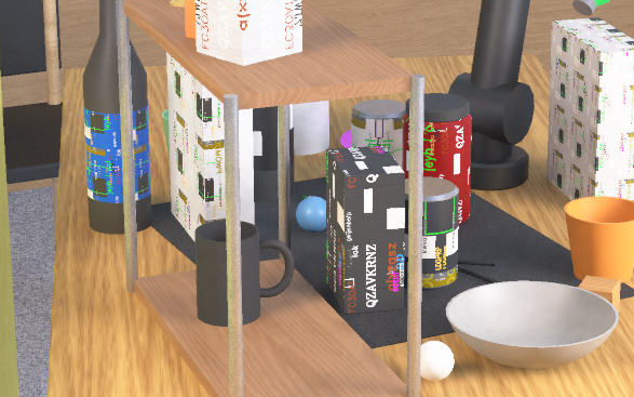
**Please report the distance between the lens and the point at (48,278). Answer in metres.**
Its depth is about 4.65 meters.

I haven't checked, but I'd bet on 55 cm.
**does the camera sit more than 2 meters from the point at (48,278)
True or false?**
True.

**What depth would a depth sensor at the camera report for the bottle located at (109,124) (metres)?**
It's 2.37 meters away.

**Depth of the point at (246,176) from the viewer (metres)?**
The depth is 2.33 meters.

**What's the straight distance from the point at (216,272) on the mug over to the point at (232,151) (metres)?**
Looks like 0.31 meters.

